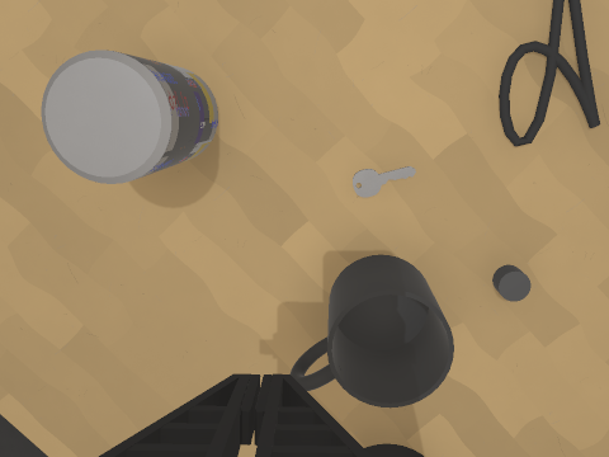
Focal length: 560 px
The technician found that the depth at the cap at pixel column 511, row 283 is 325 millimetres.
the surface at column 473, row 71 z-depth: 314 millimetres.
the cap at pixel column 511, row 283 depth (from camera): 325 millimetres.
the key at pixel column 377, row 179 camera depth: 328 millimetres.
